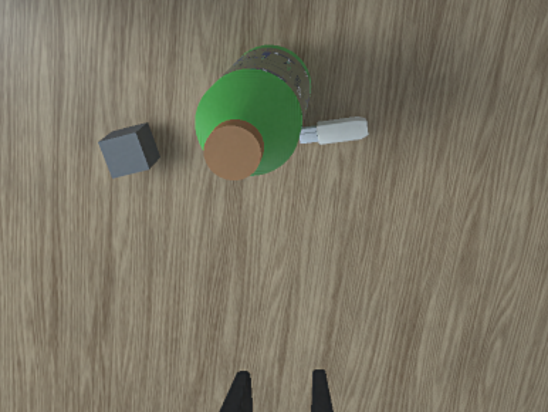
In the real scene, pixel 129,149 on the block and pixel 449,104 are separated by 25cm, point to point.
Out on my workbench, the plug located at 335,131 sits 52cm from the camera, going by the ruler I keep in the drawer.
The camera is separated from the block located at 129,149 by 53cm.
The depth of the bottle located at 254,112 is 37cm.
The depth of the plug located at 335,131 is 52cm.
